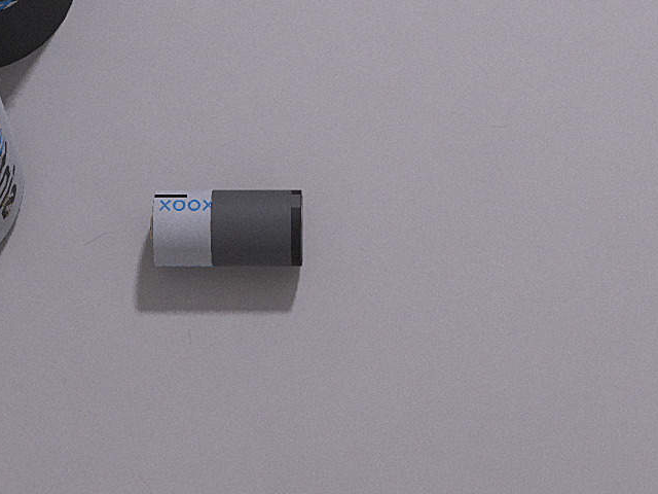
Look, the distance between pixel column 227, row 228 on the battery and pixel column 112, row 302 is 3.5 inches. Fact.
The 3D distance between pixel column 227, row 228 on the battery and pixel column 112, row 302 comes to 3.5 inches.
